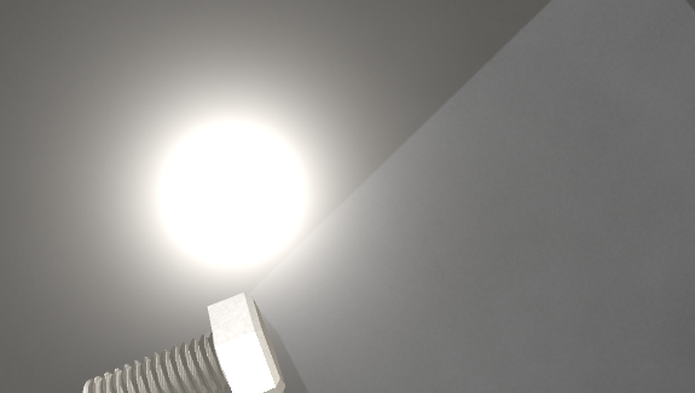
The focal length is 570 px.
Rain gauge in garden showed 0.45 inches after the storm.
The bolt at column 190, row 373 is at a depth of 4.1 inches.
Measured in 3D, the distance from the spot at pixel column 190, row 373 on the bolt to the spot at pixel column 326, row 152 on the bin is 2 inches.
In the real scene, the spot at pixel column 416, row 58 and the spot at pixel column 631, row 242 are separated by 2.6 inches, point to point.
